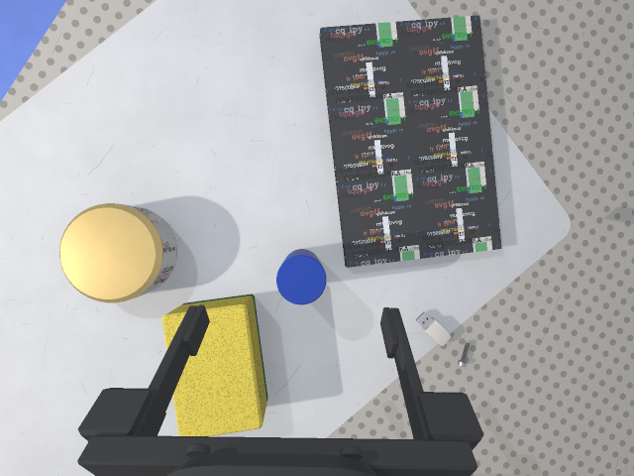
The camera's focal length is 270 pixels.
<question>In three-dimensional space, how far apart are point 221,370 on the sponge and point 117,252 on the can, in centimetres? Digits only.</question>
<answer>13.2</answer>
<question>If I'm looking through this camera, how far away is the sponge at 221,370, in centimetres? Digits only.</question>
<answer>23</answer>
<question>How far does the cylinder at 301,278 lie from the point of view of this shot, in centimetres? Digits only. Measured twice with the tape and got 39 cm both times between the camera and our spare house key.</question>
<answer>20.1</answer>
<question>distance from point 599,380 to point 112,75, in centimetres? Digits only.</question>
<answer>58.4</answer>
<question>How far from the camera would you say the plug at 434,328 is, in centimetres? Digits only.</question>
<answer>27</answer>
